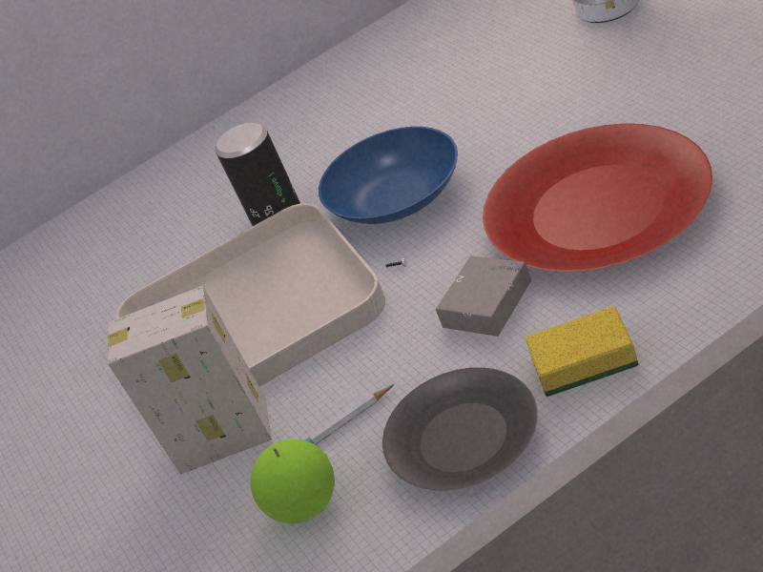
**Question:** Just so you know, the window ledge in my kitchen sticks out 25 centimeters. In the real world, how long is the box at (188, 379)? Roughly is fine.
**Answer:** approximately 17 centimeters

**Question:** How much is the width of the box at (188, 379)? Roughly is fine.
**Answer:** approximately 11 centimeters

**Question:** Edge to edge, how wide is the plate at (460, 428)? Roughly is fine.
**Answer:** approximately 15 centimeters

